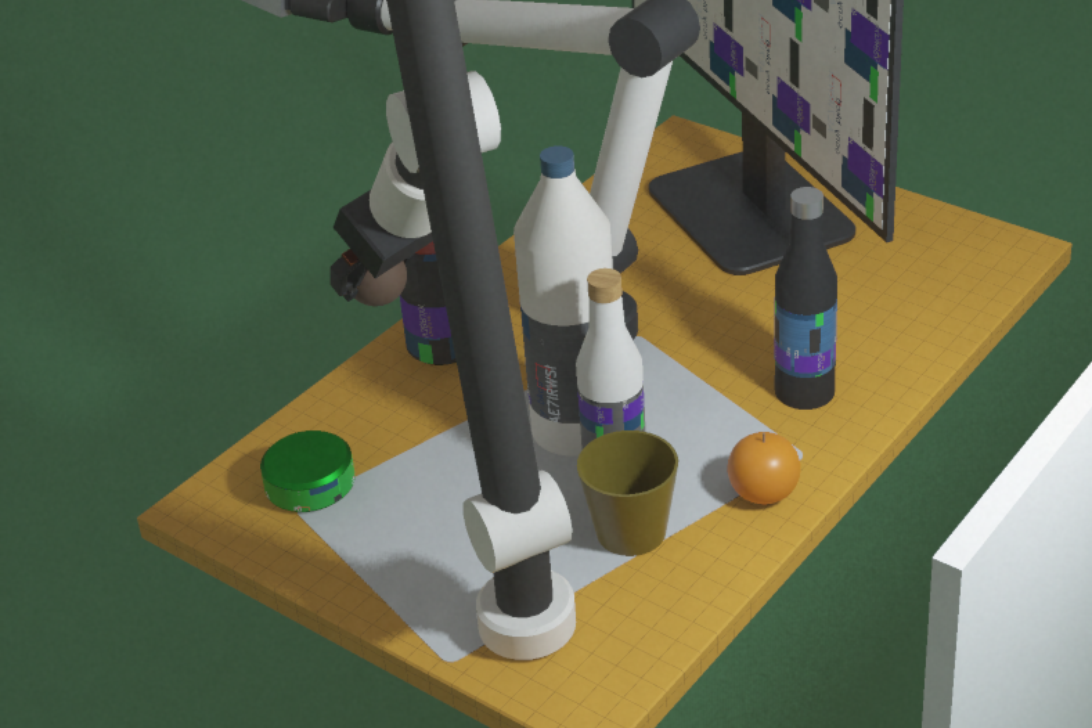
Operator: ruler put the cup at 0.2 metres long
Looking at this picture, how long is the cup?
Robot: 0.2 metres
